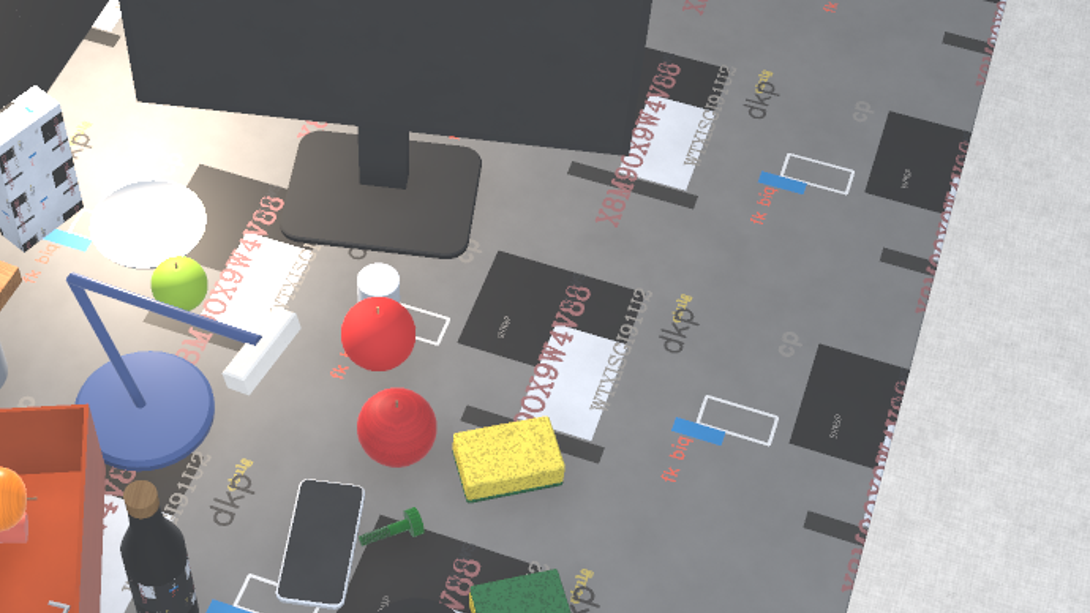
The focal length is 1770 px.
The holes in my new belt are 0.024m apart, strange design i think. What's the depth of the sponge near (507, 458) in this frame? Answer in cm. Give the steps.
Actual span ≈ 10.5 cm
Edges: (459, 469), (558, 449)
Span in the image = sqrt((558 - 459)^2 + (469 - 449)^2) = 101 px
Depth = focal length * actual span / span in the image = 1770 * 10.5 / 101 = 184.0 cm
